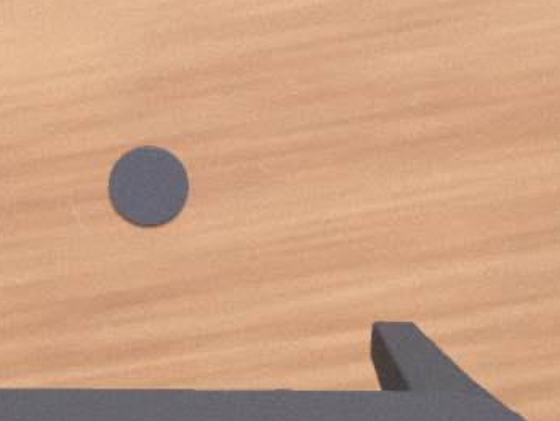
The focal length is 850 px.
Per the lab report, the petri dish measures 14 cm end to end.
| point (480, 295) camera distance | 28 cm |
